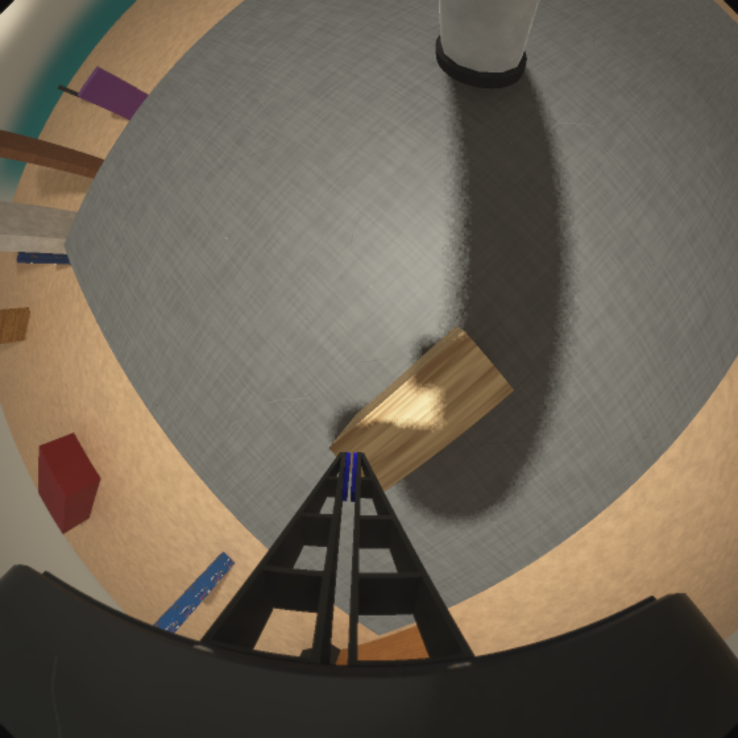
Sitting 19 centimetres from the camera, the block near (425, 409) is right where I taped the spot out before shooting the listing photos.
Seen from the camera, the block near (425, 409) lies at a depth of 19 centimetres.
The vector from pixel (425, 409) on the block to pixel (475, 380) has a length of 3.5 centimetres.
